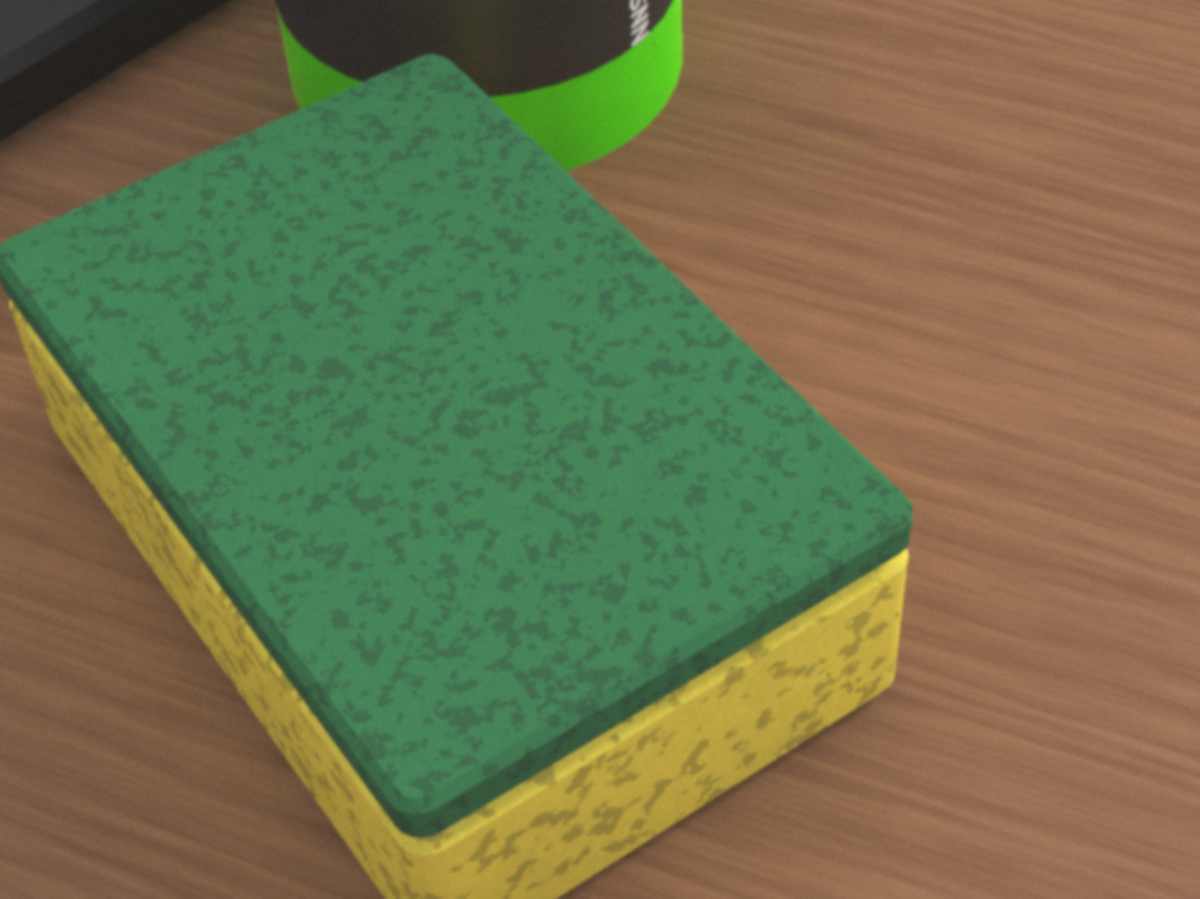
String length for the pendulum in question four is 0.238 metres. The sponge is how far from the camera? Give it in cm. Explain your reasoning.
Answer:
Real size ≈ 6.4 cm
Edges: (201, 637), (691, 290)
Size in pixels = √((691 - 201)² + (637 - 290)²) = 600 px
Focal length ≈ 2080 px
Distance = focal length × real size / size in pixels = 2080 × 6.4 / 600 = 22.2 cm
